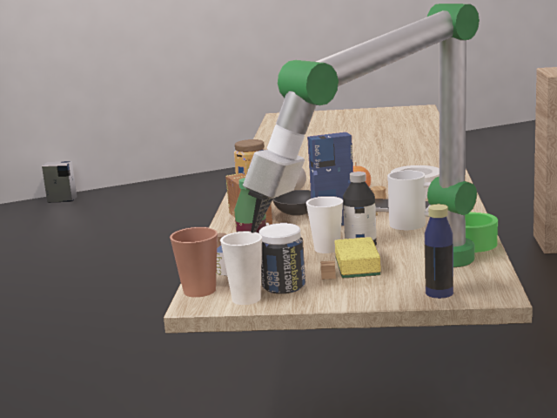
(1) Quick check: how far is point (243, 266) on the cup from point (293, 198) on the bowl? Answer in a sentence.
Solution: That's roughly 1.8 ft.
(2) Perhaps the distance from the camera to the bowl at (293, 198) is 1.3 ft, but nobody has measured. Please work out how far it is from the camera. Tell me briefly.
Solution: 6.4 ft or so.
